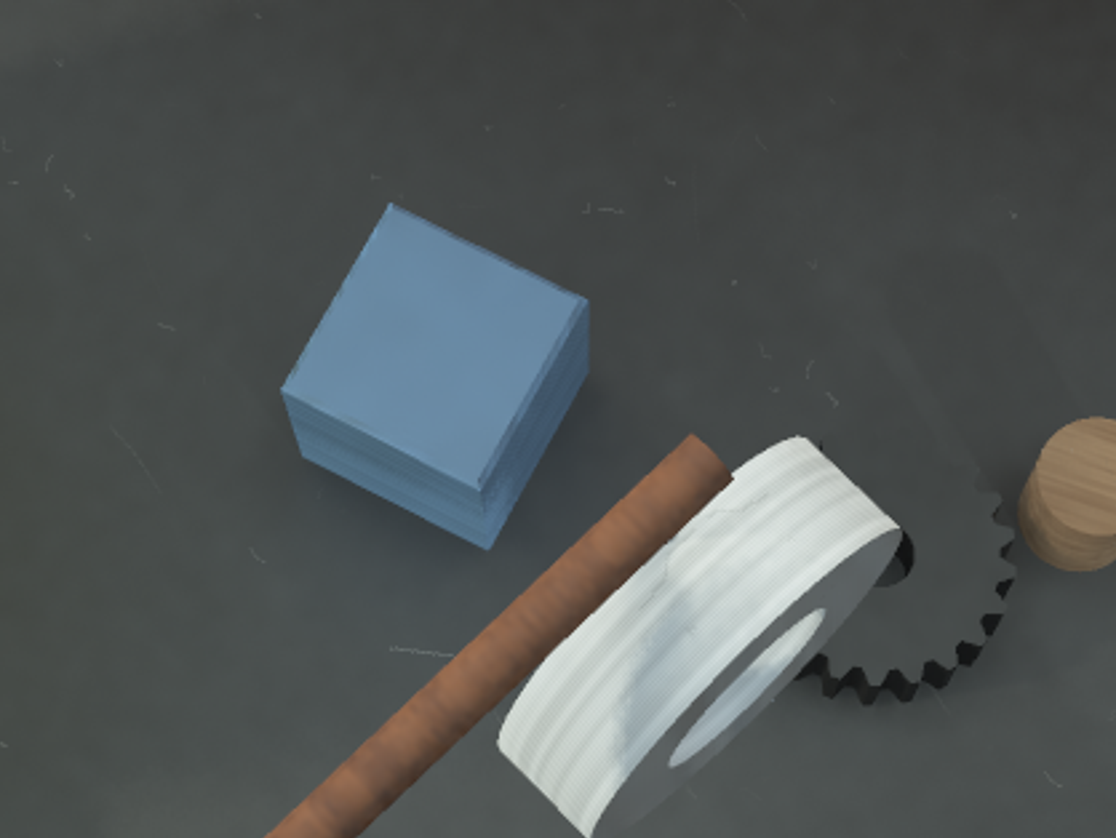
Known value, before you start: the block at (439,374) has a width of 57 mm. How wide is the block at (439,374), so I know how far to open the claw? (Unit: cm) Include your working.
Actual size = 5.7 cm (your figure)
There's nothing to calculate: the width is 5.7 cm.
